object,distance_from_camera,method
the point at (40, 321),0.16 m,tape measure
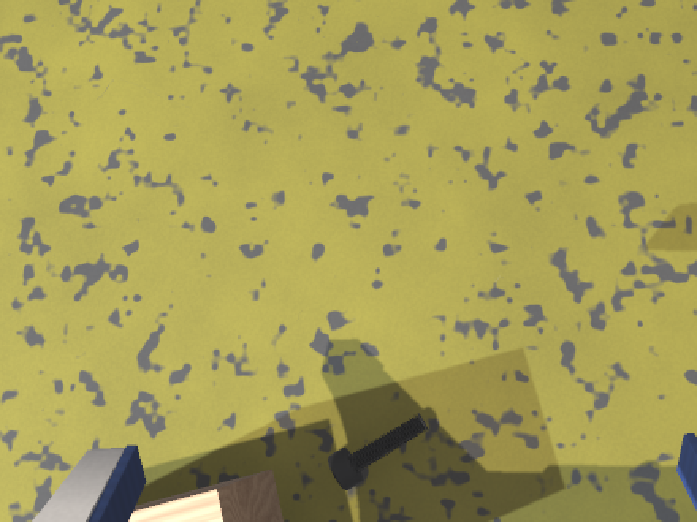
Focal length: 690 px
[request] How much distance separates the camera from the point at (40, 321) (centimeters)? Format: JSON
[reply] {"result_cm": 16}
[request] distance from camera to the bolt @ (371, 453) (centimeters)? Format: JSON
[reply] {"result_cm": 13.7}
